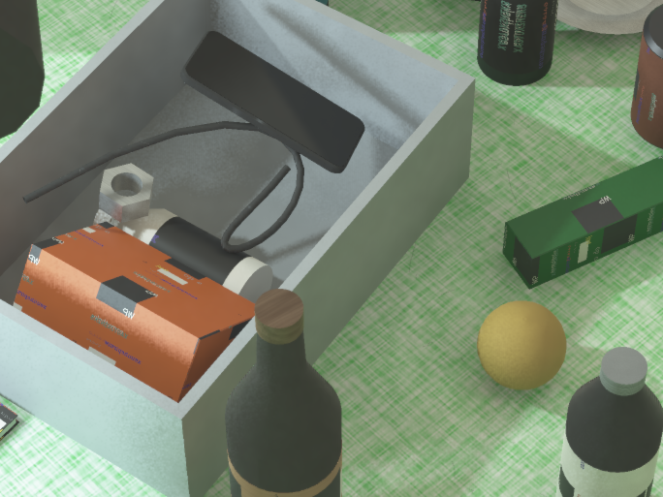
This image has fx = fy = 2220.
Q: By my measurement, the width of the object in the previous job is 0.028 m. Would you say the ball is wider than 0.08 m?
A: no
